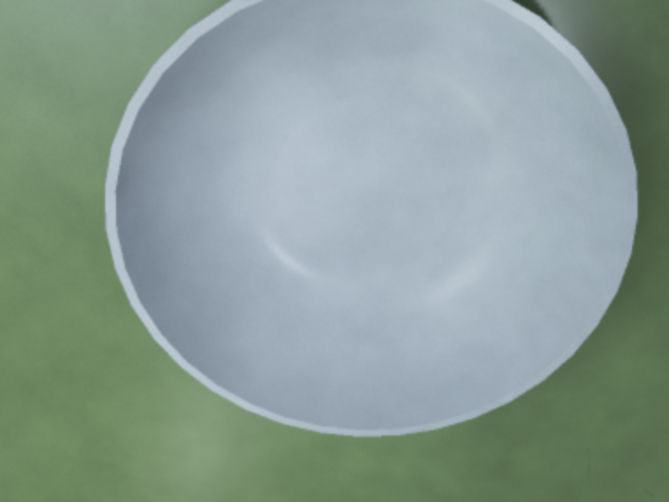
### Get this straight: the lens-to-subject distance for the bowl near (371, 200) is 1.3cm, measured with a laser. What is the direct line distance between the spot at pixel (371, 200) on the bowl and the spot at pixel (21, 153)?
12.2cm.

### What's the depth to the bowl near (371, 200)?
It looks closer to 26cm, so I'd double-check that 1.3cm.

